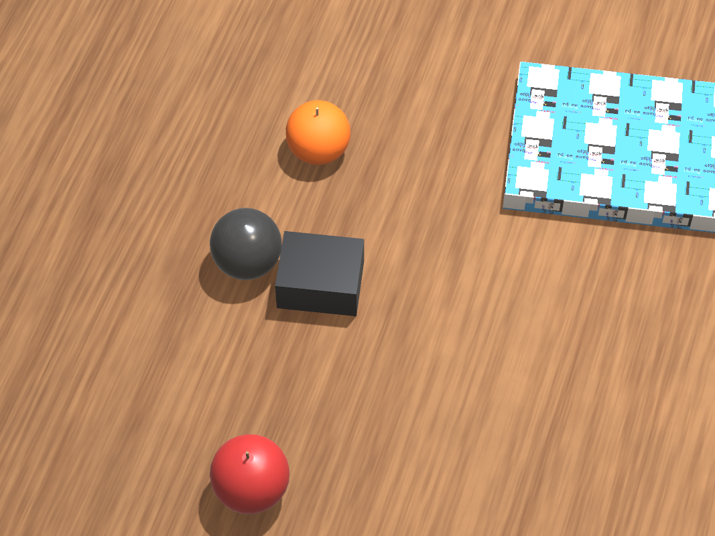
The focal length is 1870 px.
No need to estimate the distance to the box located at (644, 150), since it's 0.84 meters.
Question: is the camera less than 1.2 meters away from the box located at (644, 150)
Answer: yes

